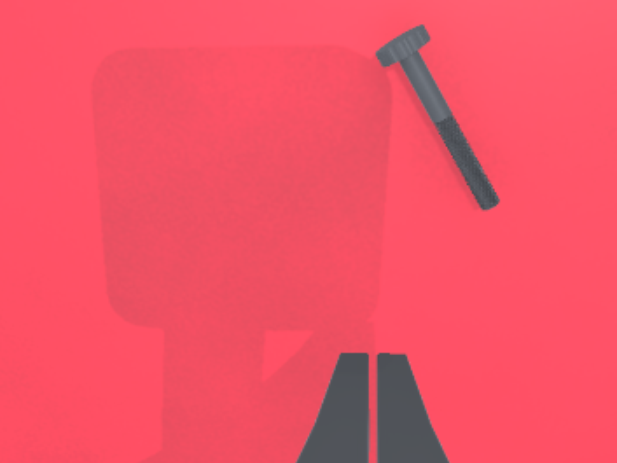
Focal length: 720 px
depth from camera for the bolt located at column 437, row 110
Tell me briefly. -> Roughly 9.4 centimetres.
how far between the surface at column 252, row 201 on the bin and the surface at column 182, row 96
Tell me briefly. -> Around 1.8 centimetres, point to point.
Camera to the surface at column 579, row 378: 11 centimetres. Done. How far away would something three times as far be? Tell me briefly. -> That comes to 33 centimetres.
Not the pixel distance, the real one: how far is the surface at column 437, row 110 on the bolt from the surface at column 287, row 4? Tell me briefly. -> It comes to 2.4 centimetres.
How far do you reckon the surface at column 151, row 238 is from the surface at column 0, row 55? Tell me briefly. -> 3.3 centimetres
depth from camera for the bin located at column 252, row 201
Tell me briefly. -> The depth is 10.5 centimetres.
